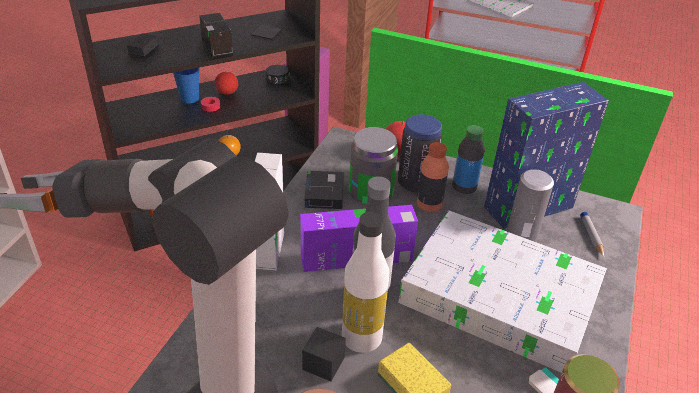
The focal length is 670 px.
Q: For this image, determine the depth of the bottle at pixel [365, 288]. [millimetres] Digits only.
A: 882
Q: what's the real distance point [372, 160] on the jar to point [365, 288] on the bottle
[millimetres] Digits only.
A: 328
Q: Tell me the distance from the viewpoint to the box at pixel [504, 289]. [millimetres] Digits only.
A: 1004
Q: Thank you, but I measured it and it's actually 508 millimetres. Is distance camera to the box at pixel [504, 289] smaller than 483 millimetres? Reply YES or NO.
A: NO
